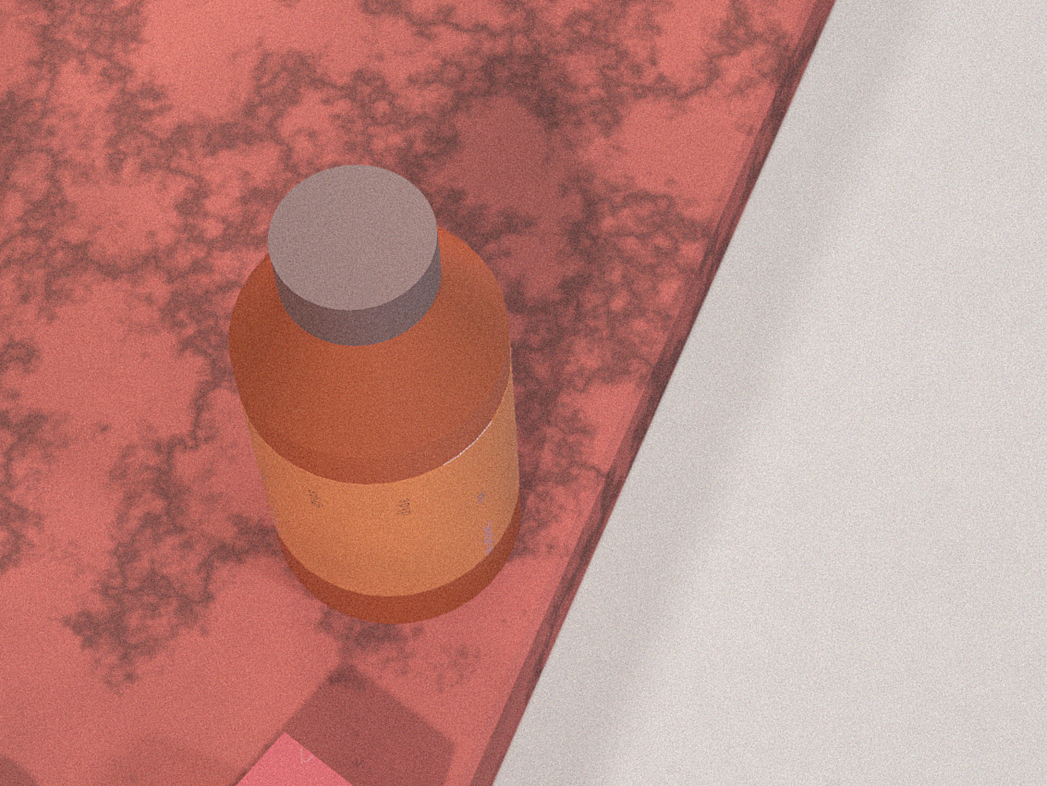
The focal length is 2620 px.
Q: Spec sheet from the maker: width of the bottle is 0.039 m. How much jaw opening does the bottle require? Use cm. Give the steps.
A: Real size = 3.9 cm, as given
Answer: 3.9 cm
